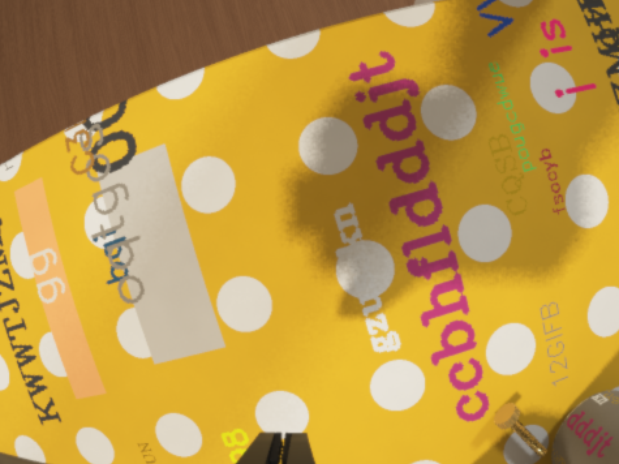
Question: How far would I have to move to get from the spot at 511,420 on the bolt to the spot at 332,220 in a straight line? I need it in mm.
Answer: 115 mm

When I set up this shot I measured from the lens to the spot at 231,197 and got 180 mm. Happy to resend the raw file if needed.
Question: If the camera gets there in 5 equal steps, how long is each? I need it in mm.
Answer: 36 mm

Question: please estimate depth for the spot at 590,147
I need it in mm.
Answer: 167 mm

